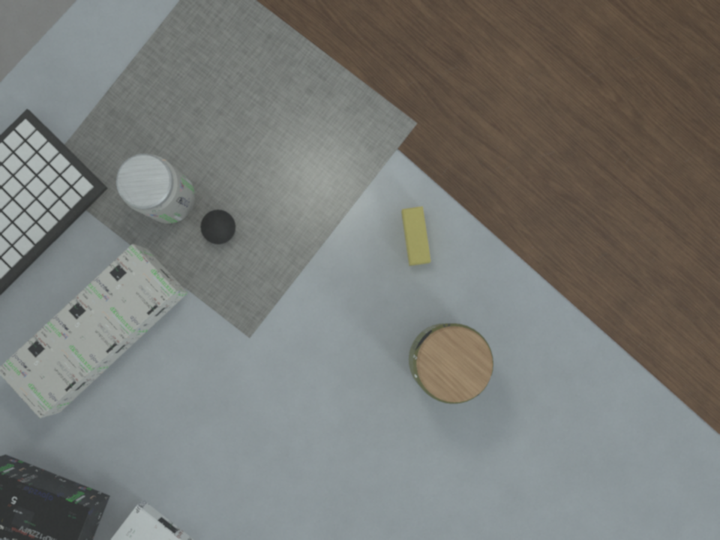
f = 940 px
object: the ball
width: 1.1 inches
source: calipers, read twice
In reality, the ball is 1.1 inches wide.
